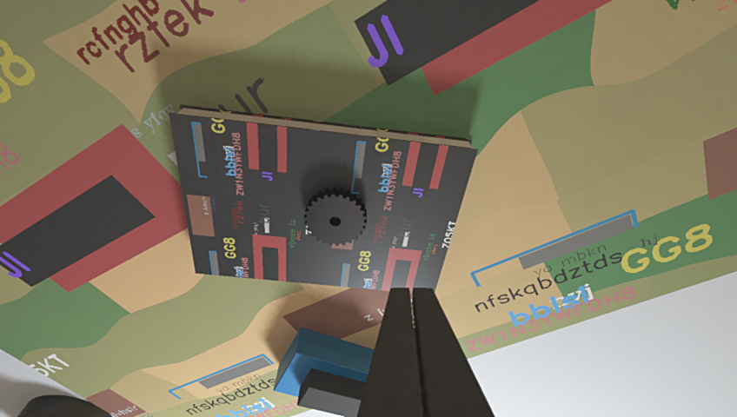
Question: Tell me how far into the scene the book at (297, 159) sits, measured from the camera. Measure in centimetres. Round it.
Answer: Approximately 22 centimetres.

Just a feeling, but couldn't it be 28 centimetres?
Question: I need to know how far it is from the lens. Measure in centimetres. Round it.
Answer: Approximately 22 centimetres.

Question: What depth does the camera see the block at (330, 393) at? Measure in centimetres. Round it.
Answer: Approximately 30 centimetres.

